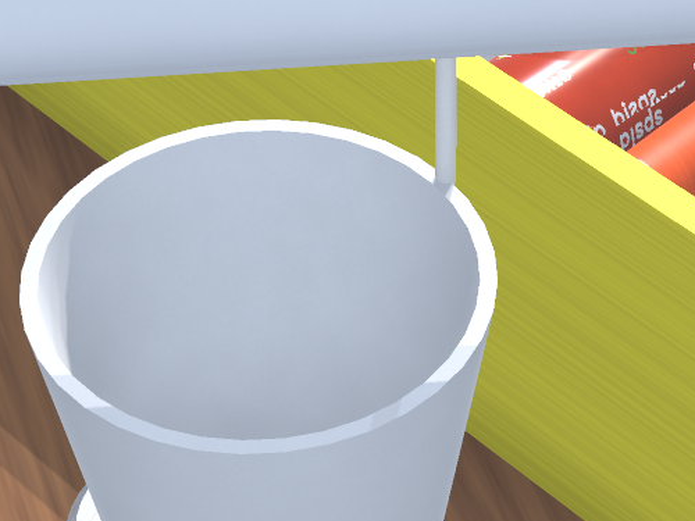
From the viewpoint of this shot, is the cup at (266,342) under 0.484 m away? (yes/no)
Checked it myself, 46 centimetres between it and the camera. yes
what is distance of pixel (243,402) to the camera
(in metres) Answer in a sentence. The camera is 0.467 m from pixel (243,402).
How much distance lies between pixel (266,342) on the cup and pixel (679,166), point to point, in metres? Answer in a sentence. It comes to 0.404 m.
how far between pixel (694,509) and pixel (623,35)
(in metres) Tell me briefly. Straight line: 0.443 m.
